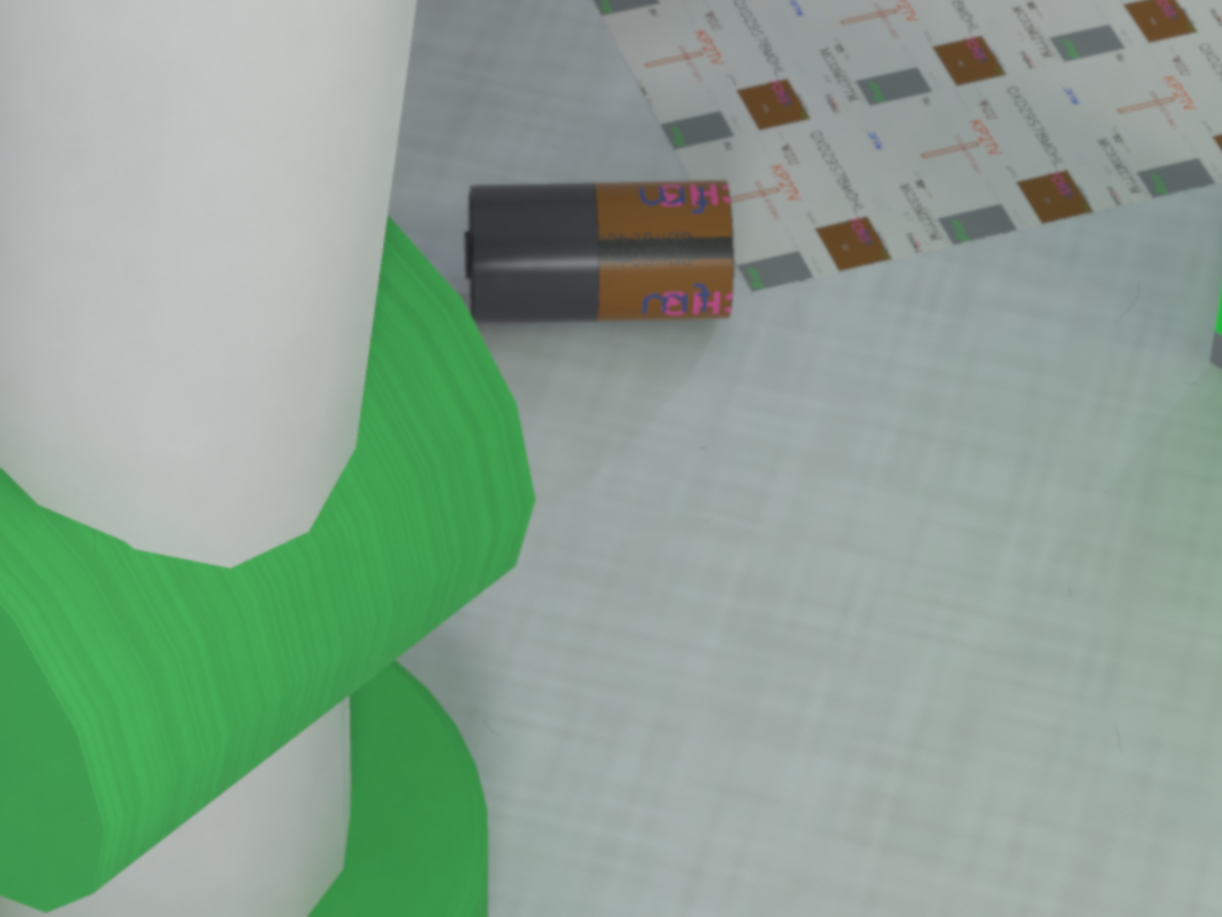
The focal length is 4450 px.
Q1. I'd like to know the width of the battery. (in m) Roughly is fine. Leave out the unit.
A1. 0.03

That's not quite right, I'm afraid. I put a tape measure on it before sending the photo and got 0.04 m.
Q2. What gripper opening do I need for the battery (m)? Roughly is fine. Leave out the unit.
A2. 0.04

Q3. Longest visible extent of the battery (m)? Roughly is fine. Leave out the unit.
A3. 0.08

